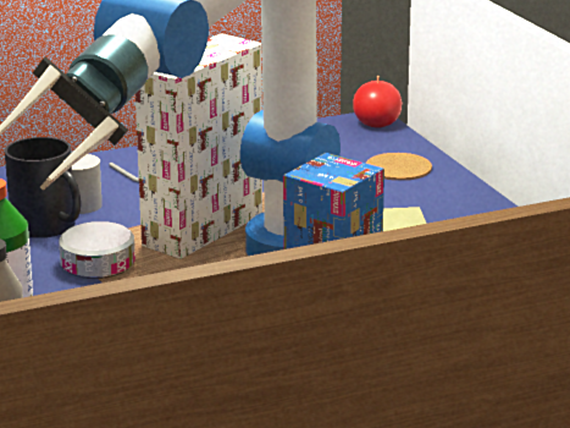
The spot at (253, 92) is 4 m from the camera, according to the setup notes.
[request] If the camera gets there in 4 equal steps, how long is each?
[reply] 1 m
